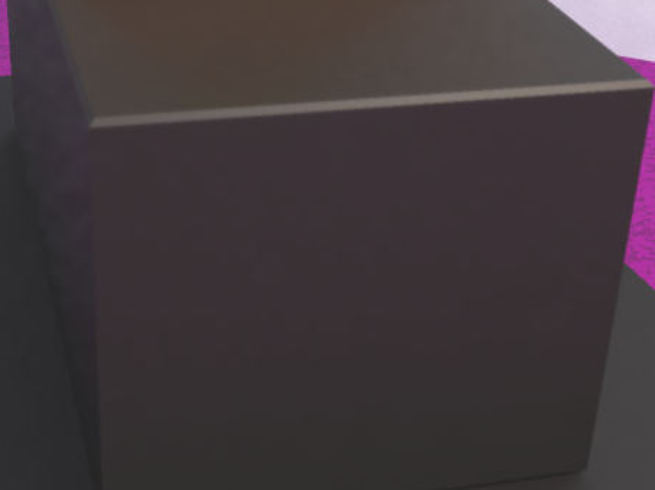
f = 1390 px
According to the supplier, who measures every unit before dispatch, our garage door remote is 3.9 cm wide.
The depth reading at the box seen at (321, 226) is 17 cm.
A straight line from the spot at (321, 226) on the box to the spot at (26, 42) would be 9.2 cm long.
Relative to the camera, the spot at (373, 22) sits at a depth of 18.8 cm.
